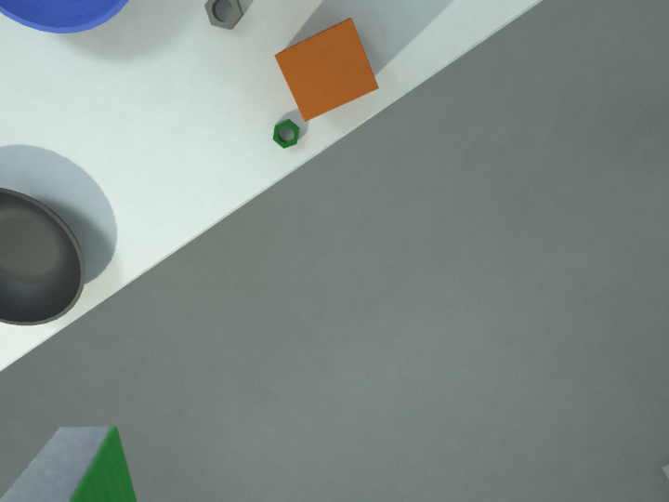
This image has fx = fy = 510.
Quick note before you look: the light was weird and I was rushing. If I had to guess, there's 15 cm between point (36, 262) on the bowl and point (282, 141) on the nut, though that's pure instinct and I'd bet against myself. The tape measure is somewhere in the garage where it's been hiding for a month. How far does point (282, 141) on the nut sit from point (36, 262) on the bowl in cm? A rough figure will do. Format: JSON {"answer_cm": 21}
